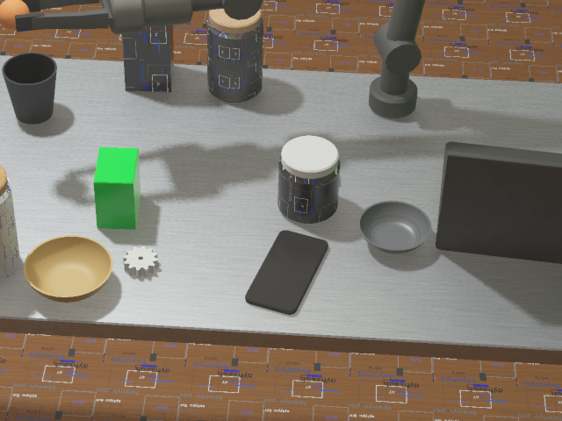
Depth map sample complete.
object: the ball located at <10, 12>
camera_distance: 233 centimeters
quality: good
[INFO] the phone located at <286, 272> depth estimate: 234 centimeters
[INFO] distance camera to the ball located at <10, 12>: 233 centimeters
